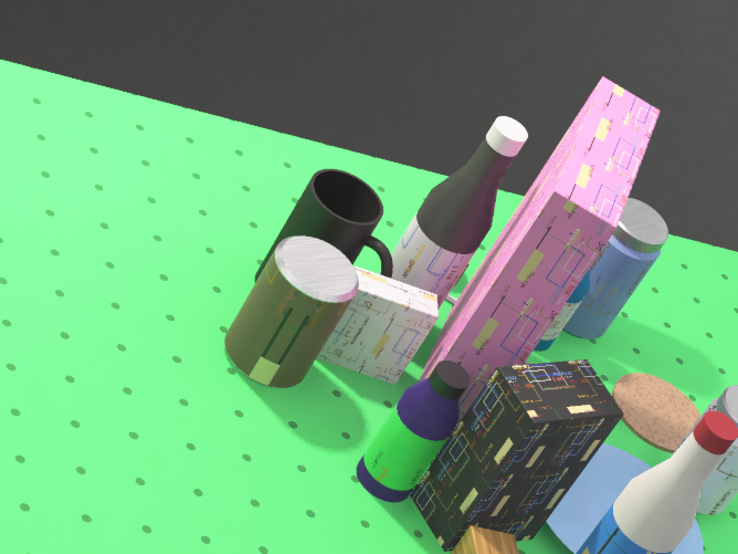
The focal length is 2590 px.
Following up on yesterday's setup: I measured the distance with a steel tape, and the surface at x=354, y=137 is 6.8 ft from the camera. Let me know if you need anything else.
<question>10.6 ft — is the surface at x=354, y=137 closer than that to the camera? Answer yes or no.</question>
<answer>yes</answer>
